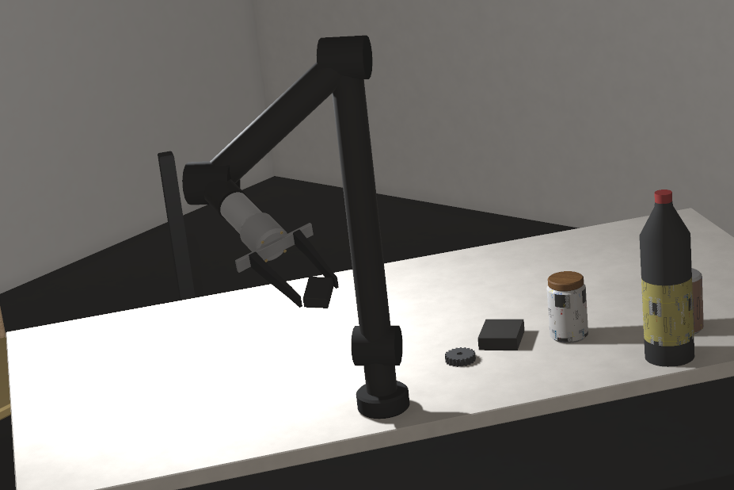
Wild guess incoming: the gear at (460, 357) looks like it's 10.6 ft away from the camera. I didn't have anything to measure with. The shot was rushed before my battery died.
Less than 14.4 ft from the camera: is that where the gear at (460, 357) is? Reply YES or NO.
YES
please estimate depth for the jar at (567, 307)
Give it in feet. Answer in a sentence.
The jar at (567, 307) sits about 9.6 ft away.
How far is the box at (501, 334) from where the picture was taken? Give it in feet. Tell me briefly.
9.7 ft, roughly.
